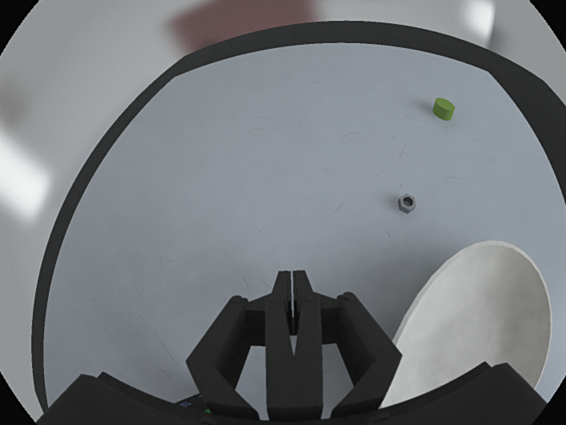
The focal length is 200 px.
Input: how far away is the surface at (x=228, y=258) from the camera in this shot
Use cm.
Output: approximately 15.7 centimeters
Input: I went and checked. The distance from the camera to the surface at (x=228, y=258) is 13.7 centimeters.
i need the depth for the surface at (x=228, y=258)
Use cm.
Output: 13.7 centimeters
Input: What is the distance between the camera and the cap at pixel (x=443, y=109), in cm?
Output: approximately 13.8 centimeters
